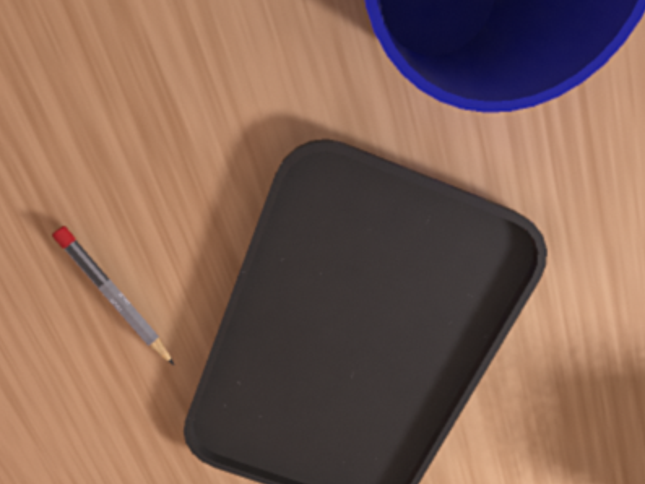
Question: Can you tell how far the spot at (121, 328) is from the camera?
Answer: Roughly 305 mm

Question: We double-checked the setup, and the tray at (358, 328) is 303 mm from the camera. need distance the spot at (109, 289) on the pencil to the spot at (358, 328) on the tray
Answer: Roughly 129 mm

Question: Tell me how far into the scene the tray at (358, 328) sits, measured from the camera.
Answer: 303 mm

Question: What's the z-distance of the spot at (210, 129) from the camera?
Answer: Roughly 276 mm

